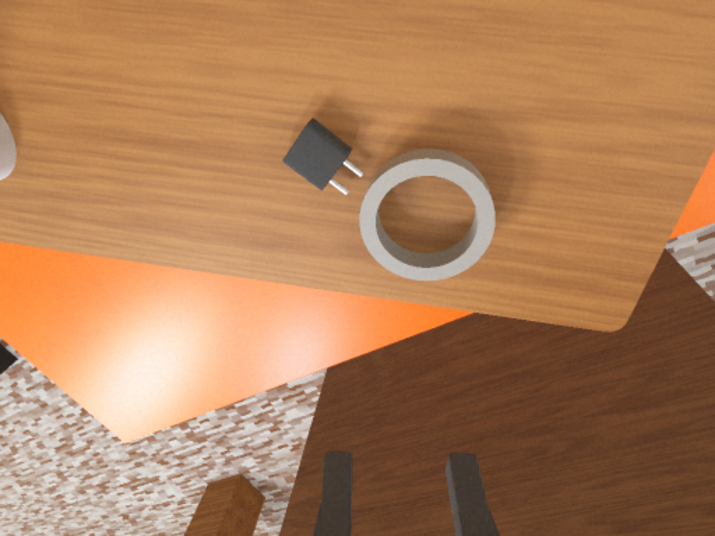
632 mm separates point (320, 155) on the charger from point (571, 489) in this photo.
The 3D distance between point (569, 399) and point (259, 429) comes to 1776 mm.
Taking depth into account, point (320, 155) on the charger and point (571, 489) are 632 mm apart.
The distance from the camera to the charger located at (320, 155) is 393 mm.
